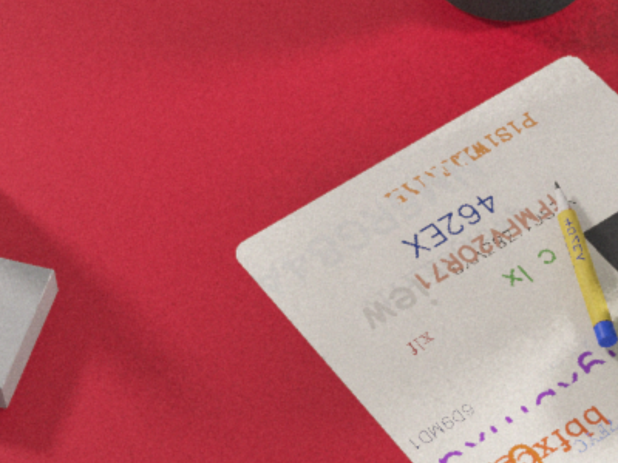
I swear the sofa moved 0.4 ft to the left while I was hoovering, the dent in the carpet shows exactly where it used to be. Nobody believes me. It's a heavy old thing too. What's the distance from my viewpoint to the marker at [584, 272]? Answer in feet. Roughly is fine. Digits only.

5

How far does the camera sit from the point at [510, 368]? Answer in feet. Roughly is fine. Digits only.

5

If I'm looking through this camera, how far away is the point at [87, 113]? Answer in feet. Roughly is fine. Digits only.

5

